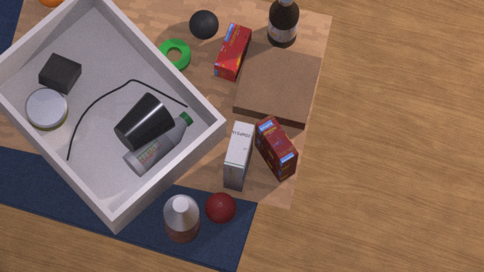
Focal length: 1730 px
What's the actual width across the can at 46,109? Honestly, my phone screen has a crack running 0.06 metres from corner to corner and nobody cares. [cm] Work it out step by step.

Depth ≈ 345.9 cm
Opposite edges: (26, 116), (66, 102)
Span in pixels = √((66 − 26)² + (116 − 102)²) = 42 px
Real span = depth × span in pixels / focal length = 345.9 × 42 / 1730 = 8.4 cm
